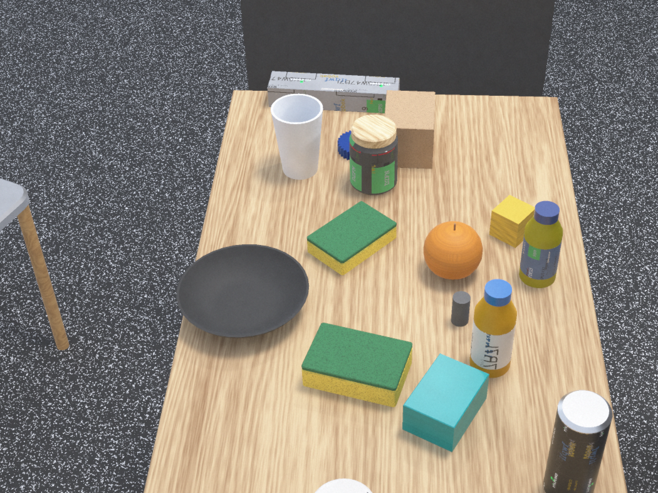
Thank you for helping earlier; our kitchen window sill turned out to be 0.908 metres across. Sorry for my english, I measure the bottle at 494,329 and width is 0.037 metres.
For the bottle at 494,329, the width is 0.037 metres.
